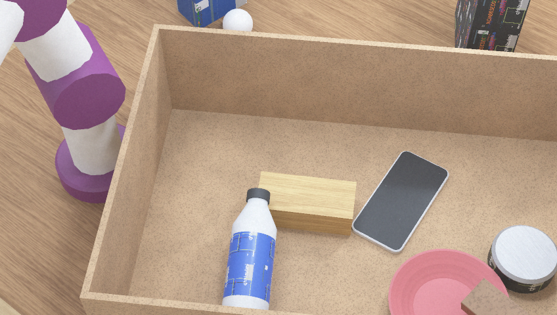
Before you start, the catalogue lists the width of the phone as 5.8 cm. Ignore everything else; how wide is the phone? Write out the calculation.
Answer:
True span ≈ 5.8 cm (given)
There's nothing to calculate: the width is 5.8 cm.
